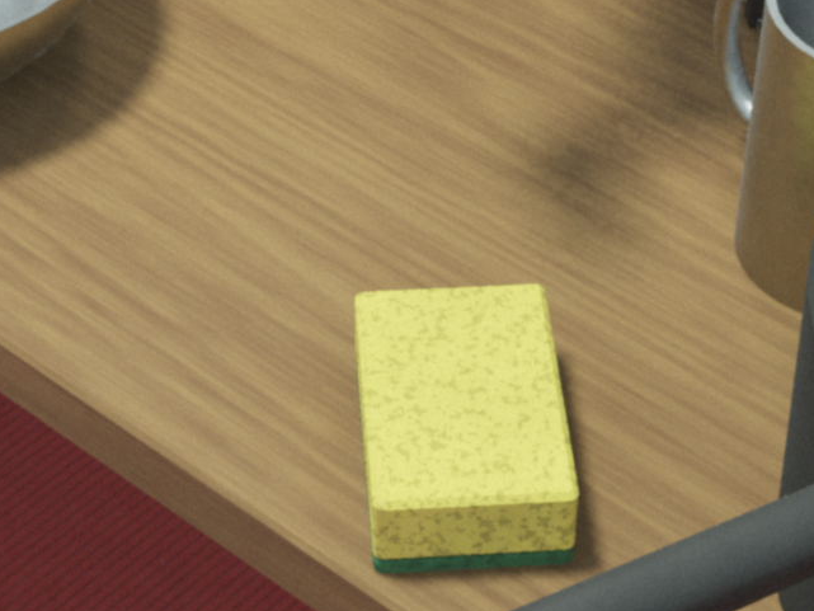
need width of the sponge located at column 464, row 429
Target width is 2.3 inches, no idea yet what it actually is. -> 2.5 inches.
